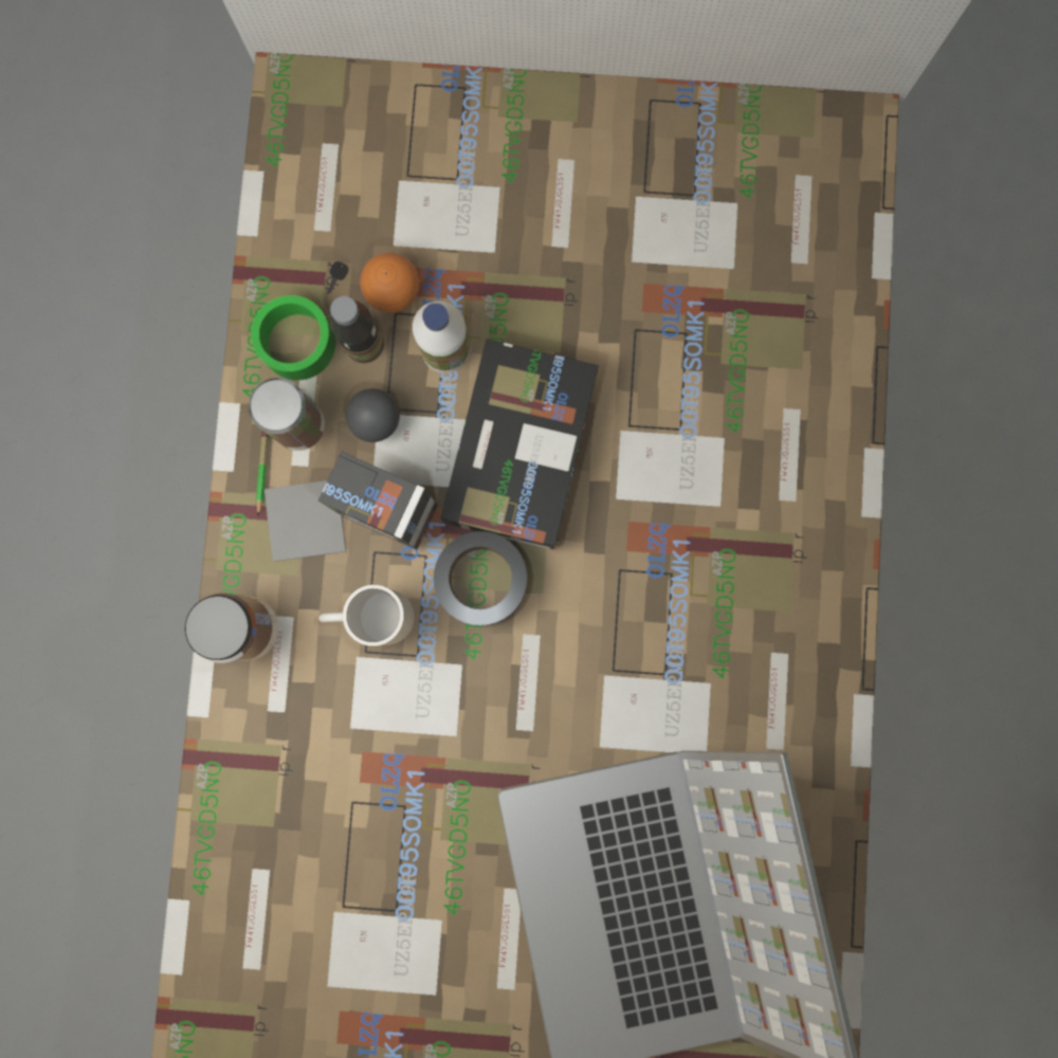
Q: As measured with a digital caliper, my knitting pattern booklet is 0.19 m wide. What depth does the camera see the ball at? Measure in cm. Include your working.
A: Physical size ≈ 6.5 cm
Edges: (345, 415), (399, 415)
Size in the image = 399 − 345 = 54 px
Focal length ≈ 1080 px
Distance = focal length × physical size ÷ size in the image = 1080 × 6.5 ÷ 54 = 130.0 cm
